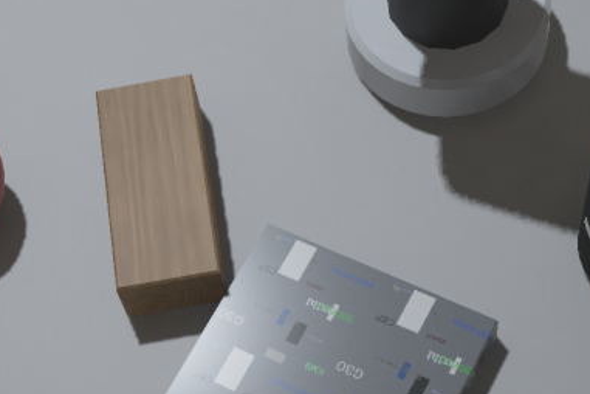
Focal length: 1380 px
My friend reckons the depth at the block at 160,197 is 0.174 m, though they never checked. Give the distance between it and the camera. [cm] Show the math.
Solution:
True span ≈ 13.4 cm
Edges: (141, 84), (174, 307)
Apparent span = √((174 - 141)² + (307 - 84)²) = 225 px
Distance from the camera = focal length × true span / apparent span = 1380 × 13.4 / 225 = 82.2 cm
